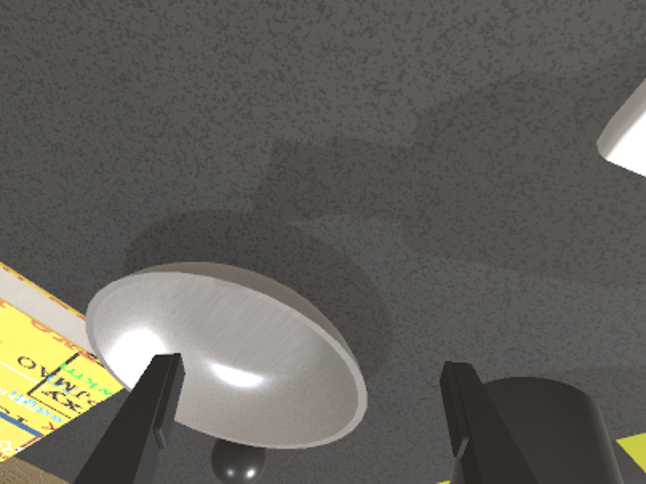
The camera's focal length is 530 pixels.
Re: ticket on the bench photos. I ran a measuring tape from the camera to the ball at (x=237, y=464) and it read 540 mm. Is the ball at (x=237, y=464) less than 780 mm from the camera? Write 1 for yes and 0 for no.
1
